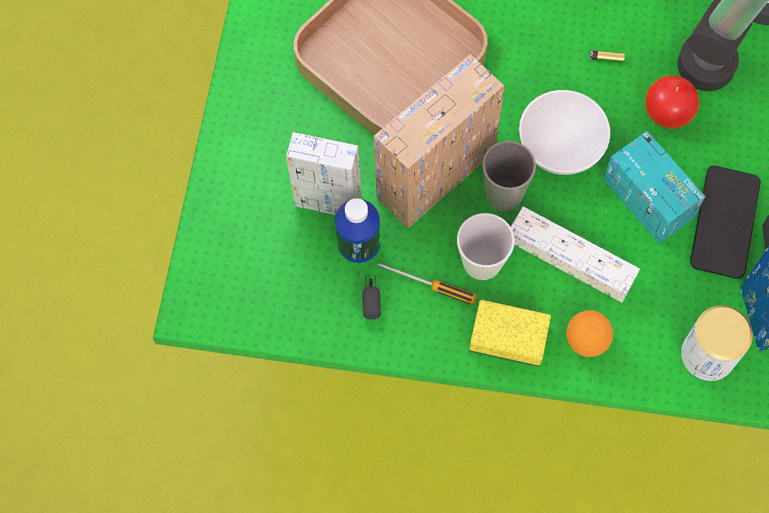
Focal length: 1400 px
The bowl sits 2.03 m from the camera.
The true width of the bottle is 0.06 m.
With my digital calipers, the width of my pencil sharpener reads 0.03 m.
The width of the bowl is 0.12 m.
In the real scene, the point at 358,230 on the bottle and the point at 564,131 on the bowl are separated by 0.36 m, point to point.
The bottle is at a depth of 1.86 m.
